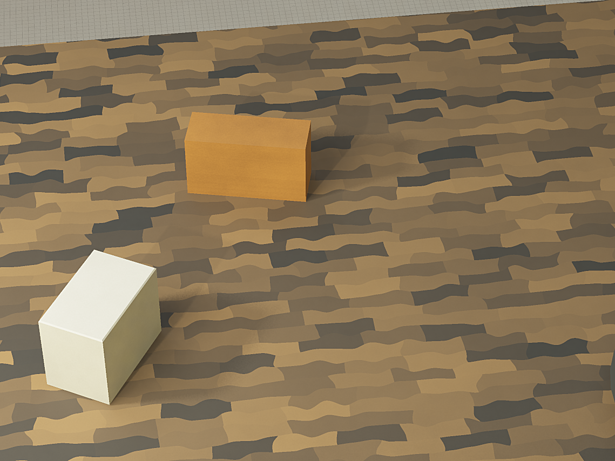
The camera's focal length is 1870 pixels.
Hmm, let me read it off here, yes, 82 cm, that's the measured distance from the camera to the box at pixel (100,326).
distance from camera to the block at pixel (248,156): 93 cm.
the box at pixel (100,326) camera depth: 82 cm.
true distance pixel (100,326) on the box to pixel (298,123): 17 cm.
